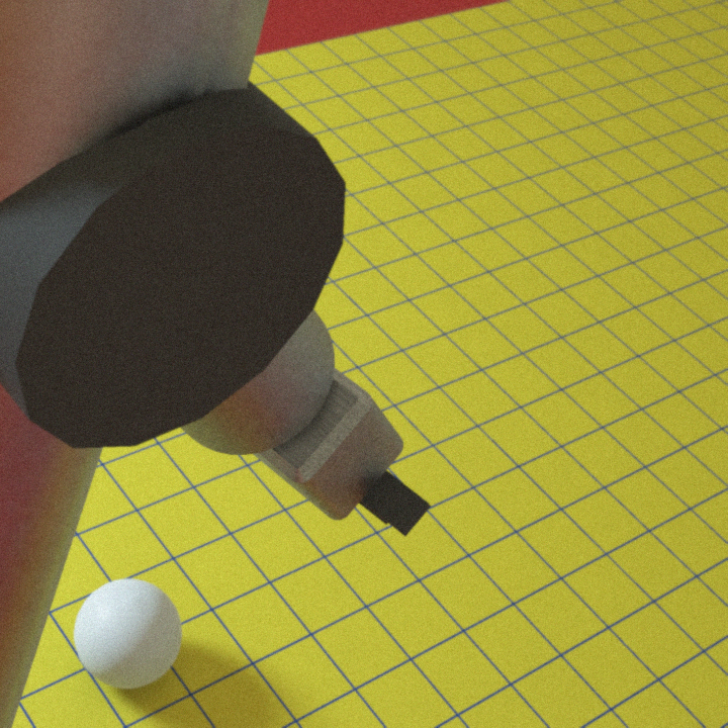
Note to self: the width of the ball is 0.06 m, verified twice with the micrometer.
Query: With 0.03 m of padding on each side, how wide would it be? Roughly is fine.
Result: 0.12 m
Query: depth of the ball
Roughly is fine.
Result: 0.75 m
